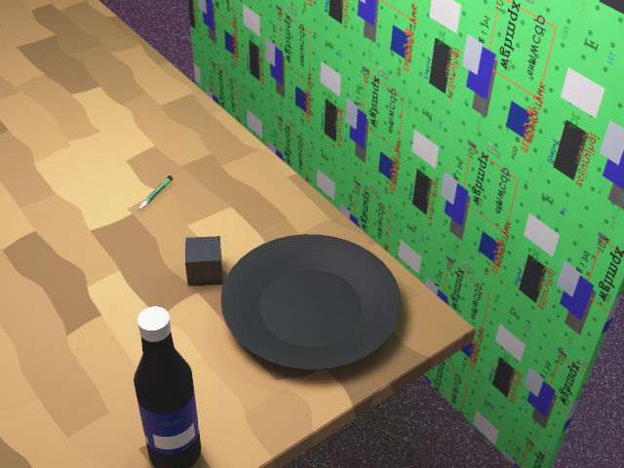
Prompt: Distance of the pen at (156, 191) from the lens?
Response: 129 cm or so.

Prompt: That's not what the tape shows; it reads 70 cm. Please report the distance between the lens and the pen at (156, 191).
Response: 70 cm.

